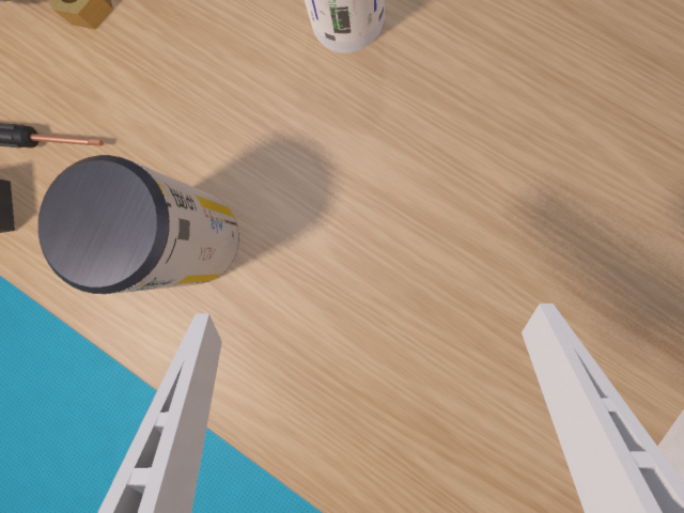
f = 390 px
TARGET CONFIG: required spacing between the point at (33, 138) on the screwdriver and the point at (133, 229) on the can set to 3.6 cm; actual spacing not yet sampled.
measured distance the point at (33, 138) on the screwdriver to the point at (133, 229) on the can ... 20 cm
